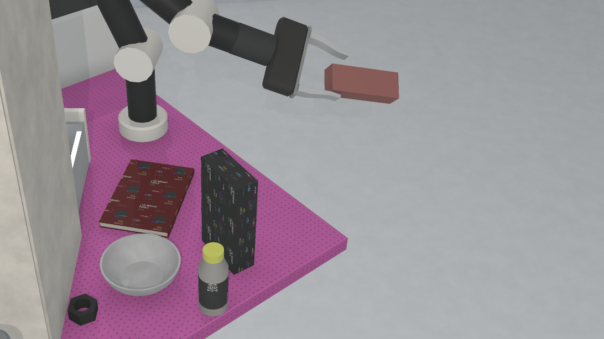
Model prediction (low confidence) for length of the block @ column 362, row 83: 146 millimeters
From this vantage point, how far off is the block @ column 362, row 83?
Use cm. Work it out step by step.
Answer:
Real size ≈ 13.7 cm
Edge pixels: (324, 78), (398, 89)
Apparent size = sqrt((398 - 324)^2 + (89 - 78)^2) = 75 px
Focal length ≈ 780 px
Distance from the camera = focal length * real size / apparent size = 780 * 13.7 / 75 = 142.5 cm
